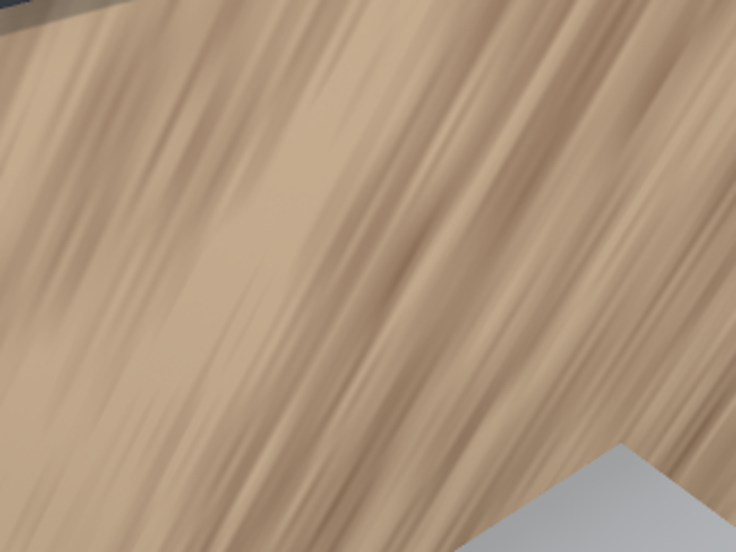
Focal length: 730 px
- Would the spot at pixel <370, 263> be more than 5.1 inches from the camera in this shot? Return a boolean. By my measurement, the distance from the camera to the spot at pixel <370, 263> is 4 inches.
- false
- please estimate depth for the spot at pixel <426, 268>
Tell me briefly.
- 4.1 inches from the camera.
